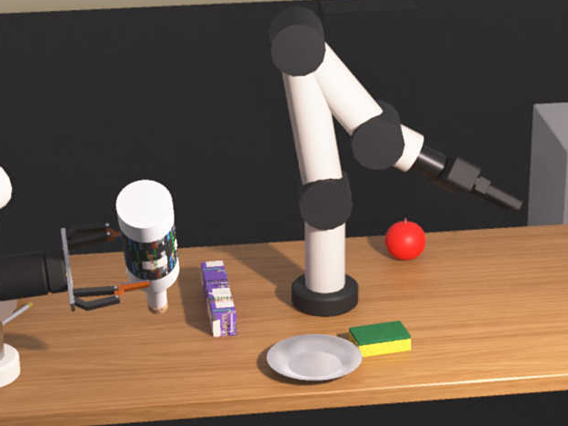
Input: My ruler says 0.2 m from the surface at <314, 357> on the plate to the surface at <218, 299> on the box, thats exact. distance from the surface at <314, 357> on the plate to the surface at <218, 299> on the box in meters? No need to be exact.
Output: 0.2 m.
